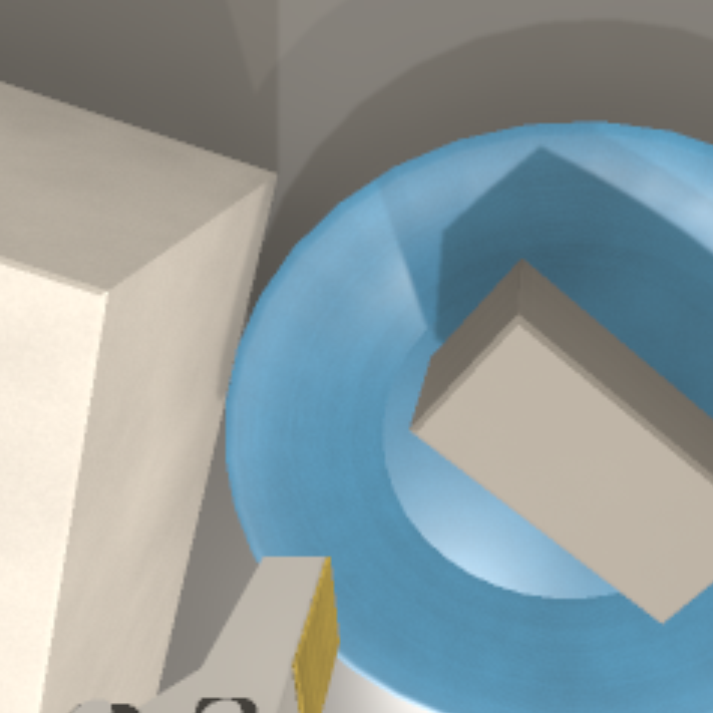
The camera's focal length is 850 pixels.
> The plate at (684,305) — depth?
20.8 cm
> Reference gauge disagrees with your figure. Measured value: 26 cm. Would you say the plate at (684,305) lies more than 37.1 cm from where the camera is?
no
